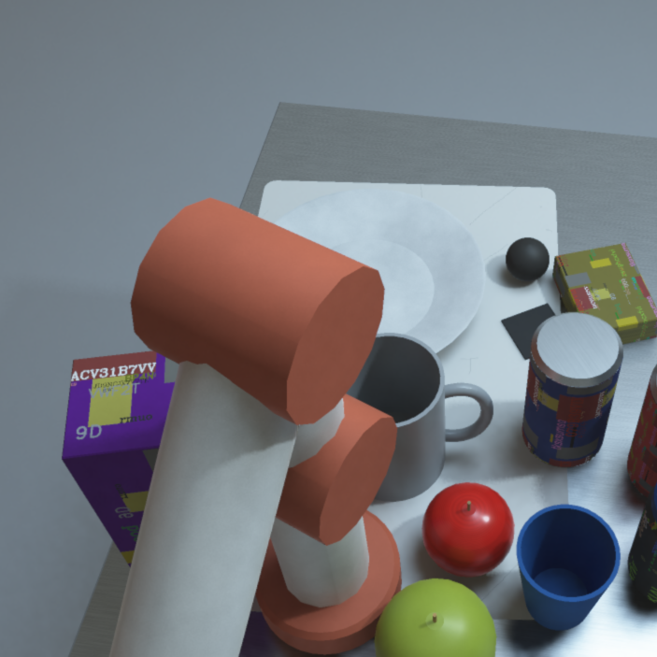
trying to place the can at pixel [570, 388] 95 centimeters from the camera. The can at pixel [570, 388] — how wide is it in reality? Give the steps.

Distance ≈ 70.2 cm
Edges: (527, 381), (612, 398)
Size in pixels = √((612 − 527)² + (398 − 381)²) = 87 px
Focal length ≈ 980 px
True size = distance × size in pixels ÷ focal length = 70.2 × 87 ÷ 980 = 6.2 cm
